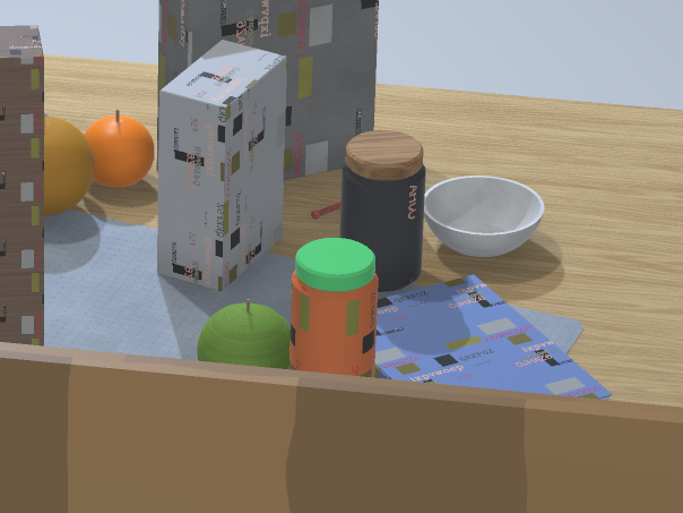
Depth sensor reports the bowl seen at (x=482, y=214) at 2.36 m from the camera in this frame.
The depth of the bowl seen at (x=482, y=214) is 2.36 m.
